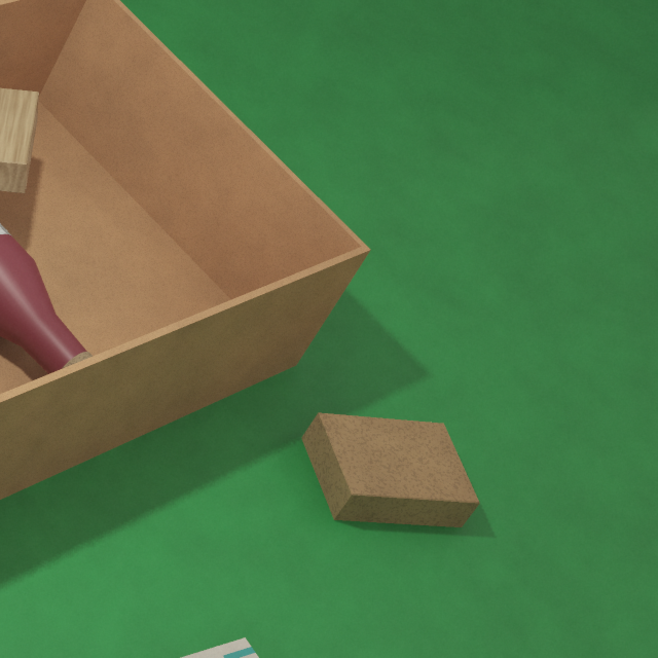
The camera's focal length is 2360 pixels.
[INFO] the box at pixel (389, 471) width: 0.11 metres
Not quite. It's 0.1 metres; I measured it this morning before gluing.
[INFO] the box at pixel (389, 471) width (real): 0.1 metres
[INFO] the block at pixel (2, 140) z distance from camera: 1.43 metres
